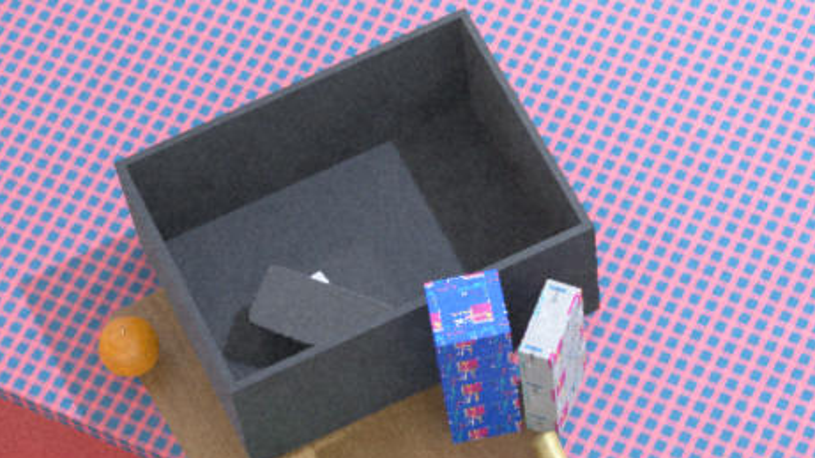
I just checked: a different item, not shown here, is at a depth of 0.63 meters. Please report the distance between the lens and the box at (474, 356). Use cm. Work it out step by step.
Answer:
Real size: about 7.4 cm
Edge pixels: (437, 363), (512, 350)
Size in pixels = sqrt((512 - 437)^2 + (363 - 350)^2) = 76 px
Focal length: about 2990 px
Distance from the camera = focal length * real size / size in pixels = 2990 * 7.4 / 76 = 291.1 cm
